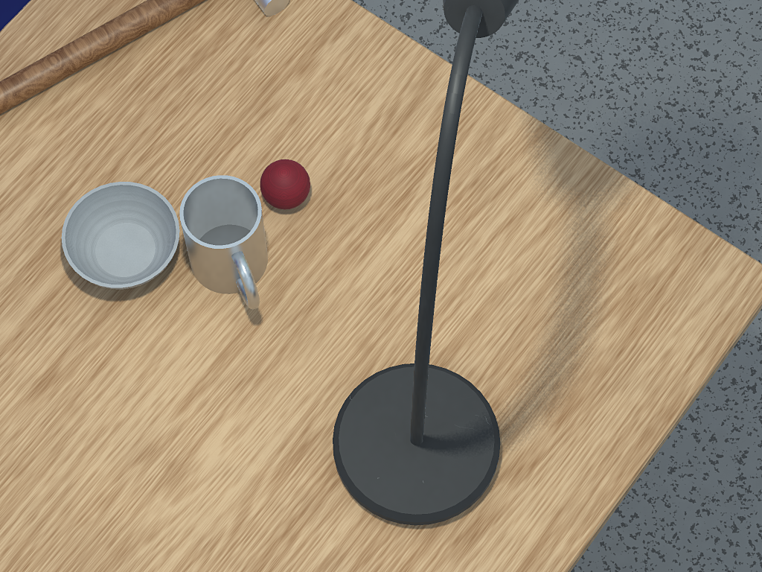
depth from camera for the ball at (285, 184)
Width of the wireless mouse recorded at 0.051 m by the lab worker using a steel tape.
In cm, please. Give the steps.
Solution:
Actual span ≈ 4.2 cm
Endpoints: (260, 184), (309, 184)
Span in pixels = 309 − 260 = 49 px
Focal length ≈ 1810 px
Depth = focal length × actual span / span in pixels = 1810 × 4.2 / 49 = 155.1 cm
